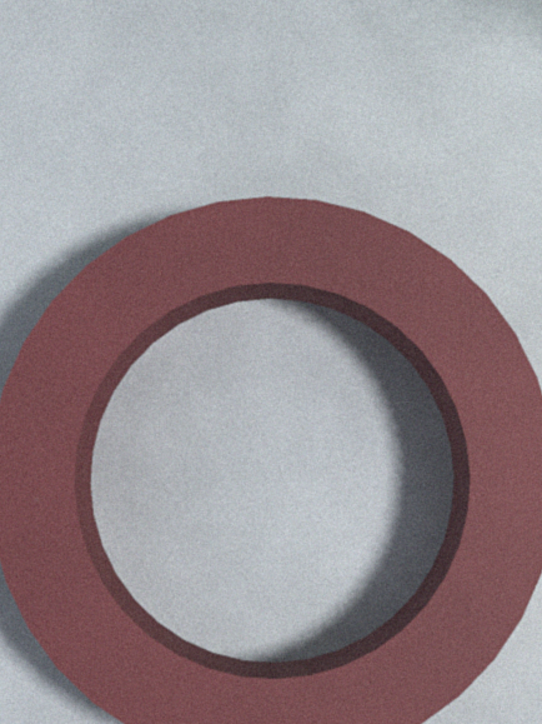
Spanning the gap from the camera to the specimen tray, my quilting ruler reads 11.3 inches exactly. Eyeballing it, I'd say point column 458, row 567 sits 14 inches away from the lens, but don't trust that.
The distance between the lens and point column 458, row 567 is 10.3 inches.
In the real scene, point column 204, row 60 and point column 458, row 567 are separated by 4.7 inches, point to point.
